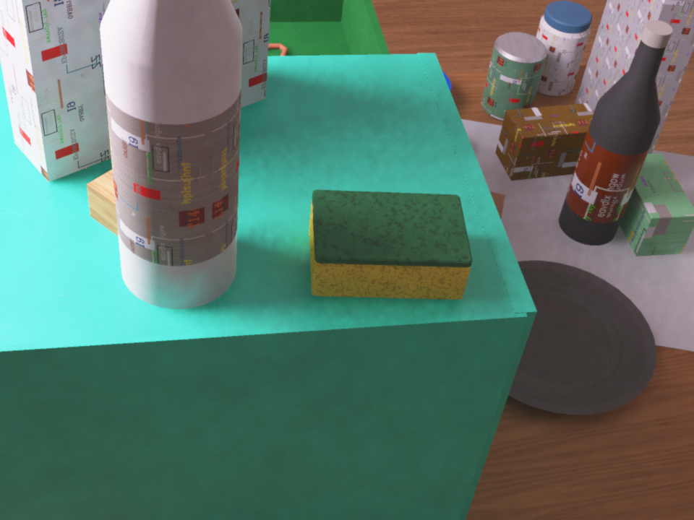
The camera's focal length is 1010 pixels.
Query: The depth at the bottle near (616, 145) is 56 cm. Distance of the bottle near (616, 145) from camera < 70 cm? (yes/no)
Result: Yes.
